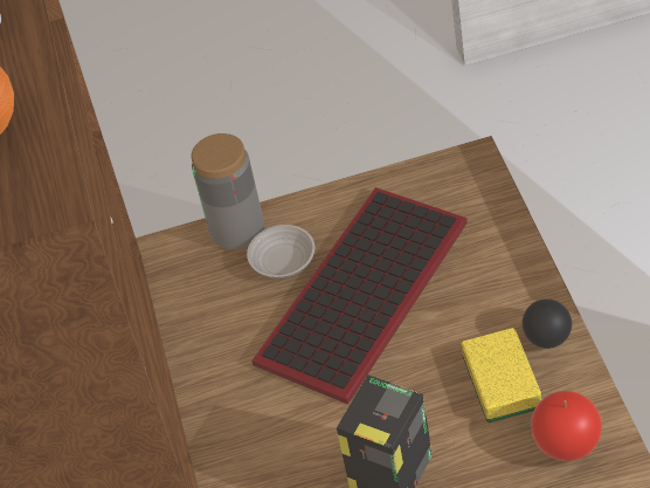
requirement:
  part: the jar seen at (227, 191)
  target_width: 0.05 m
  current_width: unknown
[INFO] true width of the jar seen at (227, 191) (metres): 0.07
